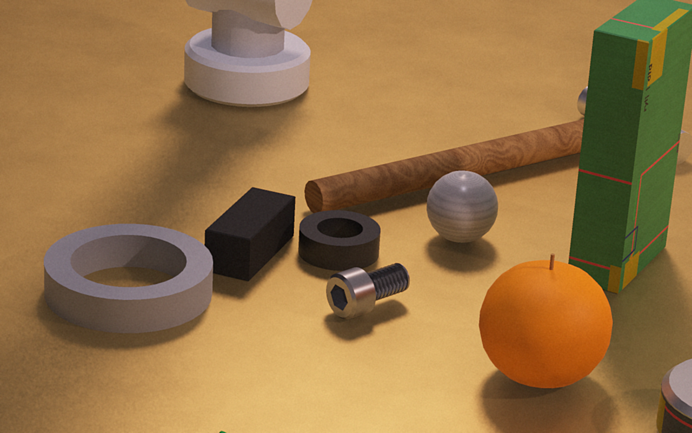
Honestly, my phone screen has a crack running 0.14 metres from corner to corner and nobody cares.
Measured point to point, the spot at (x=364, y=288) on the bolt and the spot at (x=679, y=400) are 0.23 metres apart.
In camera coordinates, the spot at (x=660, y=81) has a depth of 1.36 metres.
